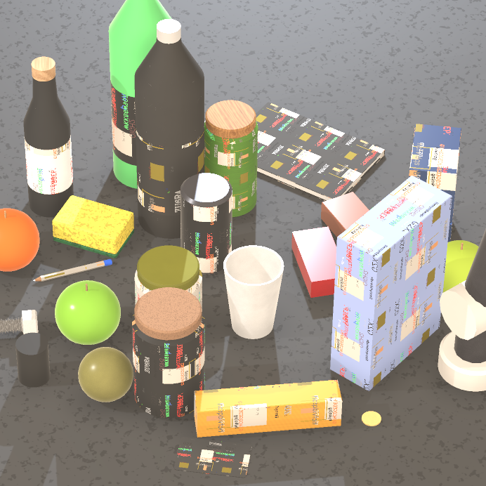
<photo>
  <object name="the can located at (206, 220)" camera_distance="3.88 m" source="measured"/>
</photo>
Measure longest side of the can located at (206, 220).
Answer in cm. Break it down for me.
Depth ≈ 388.0 cm (given)
Opposite edges: (206, 173), (206, 274)
Span in the image = 274 - 173 = 101 px
Focal length ≈ 2250 px
Physical span = depth × span in the image / focal length = 388.0 × 101 / 2250 = 17.4 cm
